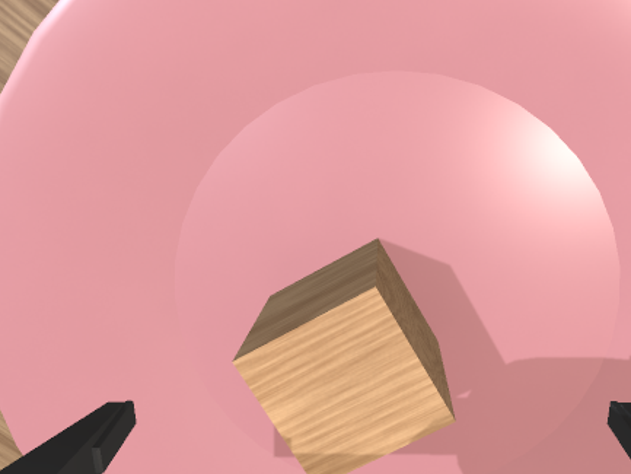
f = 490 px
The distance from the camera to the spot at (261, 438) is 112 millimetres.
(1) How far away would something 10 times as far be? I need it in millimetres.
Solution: That would be 1120 millimetres.
